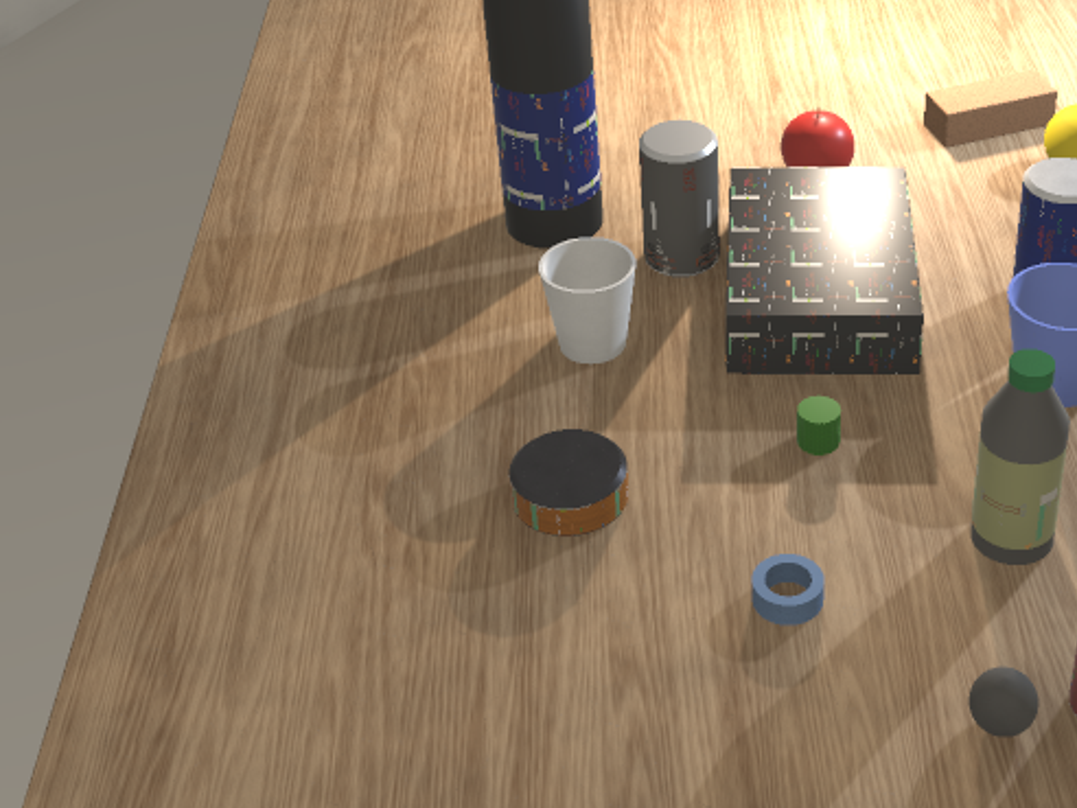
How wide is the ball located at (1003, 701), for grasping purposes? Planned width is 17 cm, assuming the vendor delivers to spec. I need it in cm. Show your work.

Depth ~ 106.0 cm
Edge pixels: (970, 702), (1038, 702)
Apparent span = 1038 - 970 = 68 px
Focal length ~ 1730 px
Real span = depth * apparent span / focal length = 106.0 * 68 / 1730 = 4.2 cm
